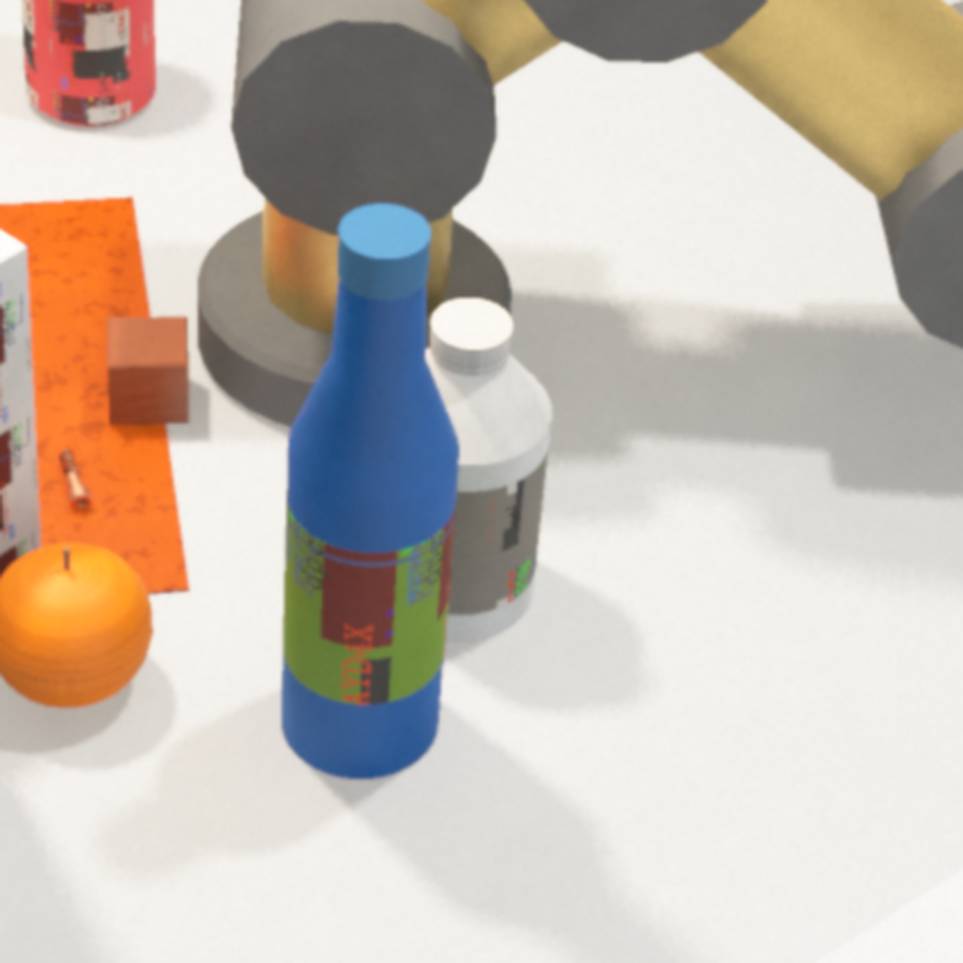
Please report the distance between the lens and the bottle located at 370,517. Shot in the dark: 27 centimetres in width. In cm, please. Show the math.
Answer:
Real span ≈ 5.8 cm
Edge pixels: (285, 486), (455, 497)
Span in pixels = √((455 − 285)² + (497 − 486)²) = 170 px
Focal length ≈ 2750 px
Distance from the camera = focal length × real span ÷ span in pixels = 2750 × 5.8 ÷ 170 = 93.8 cm
